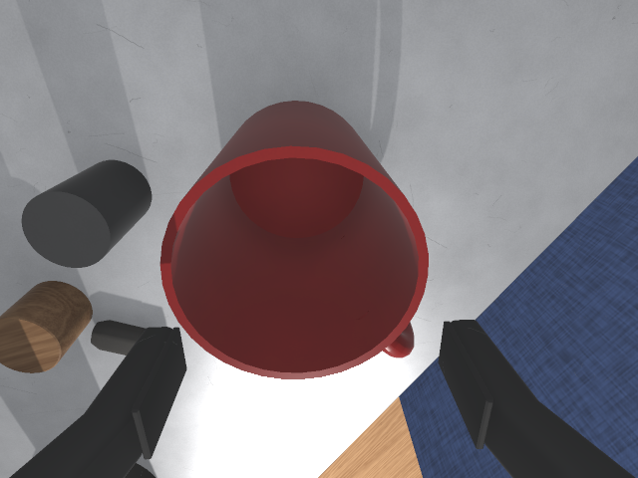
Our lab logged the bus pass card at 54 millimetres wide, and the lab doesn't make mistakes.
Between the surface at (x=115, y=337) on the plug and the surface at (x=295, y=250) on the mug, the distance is 127 millimetres.
